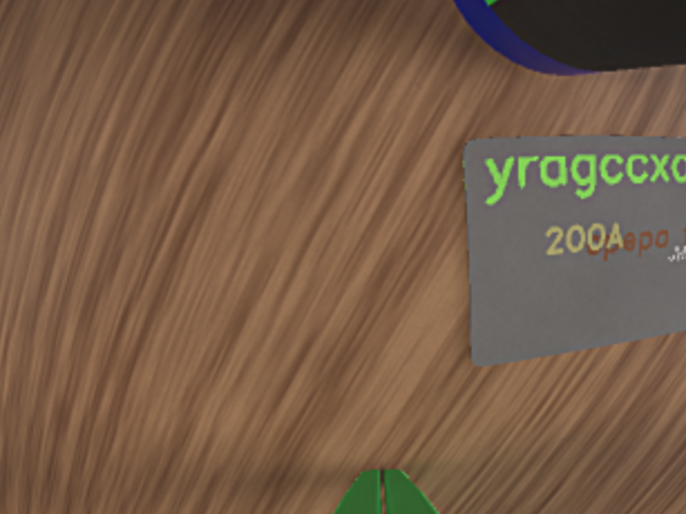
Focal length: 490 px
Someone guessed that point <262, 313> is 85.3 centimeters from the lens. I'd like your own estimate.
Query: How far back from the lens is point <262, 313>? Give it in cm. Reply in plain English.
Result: The scene depth at point <262, 313> is 10.8 centimetres.
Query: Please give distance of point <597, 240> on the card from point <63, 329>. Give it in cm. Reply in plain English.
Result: The straight-line distance between point <597, 240> on the card and point <63, 329> is 13.2 centimetres.
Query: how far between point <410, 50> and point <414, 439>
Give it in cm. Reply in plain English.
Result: Going straight from point <410, 50> to point <414, 439> covers 9.3 centimetres.
